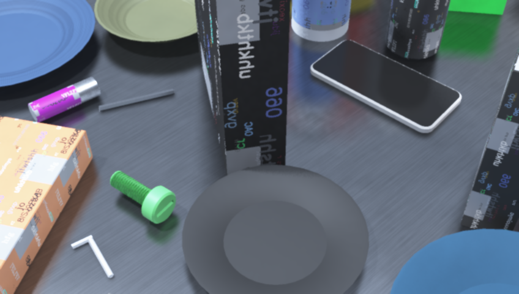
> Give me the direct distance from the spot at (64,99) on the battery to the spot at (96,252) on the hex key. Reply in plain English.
Just about 189 millimetres.
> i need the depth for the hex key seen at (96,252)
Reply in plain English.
545 millimetres, roughly.
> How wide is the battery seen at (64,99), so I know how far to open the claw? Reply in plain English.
20 millimetres wide.
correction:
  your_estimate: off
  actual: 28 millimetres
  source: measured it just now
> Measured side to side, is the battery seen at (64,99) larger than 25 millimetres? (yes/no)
yes
